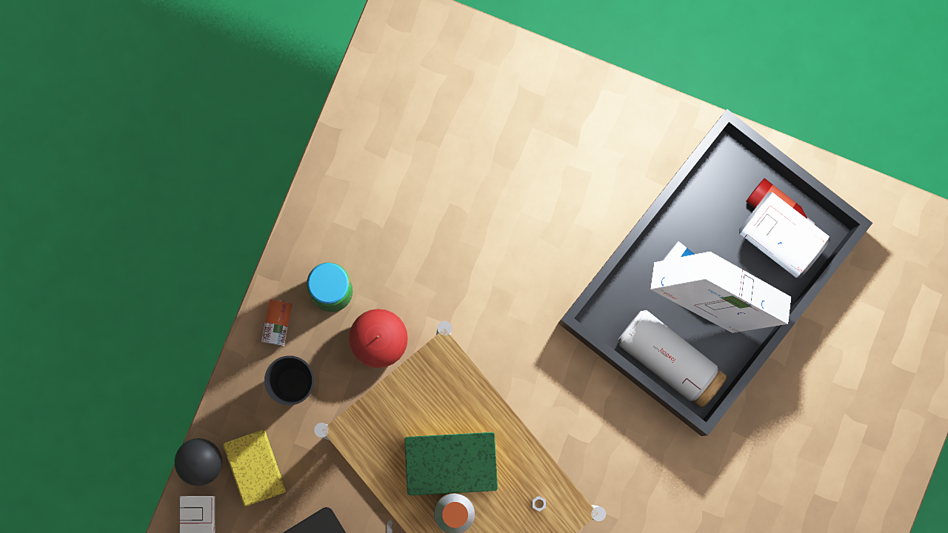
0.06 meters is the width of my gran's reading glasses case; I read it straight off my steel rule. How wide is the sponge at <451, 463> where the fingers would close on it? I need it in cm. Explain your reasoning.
Depth ≈ 274.7 cm
Edges: (449, 435), (452, 492)
Size in pixels = √((452 − 449)² + (492 − 435)²) = 57 px
Focal length ≈ 2290 px
Physical size = depth × size in pixels / focal length = 274.7 × 57 / 2290 = 6.8 cm
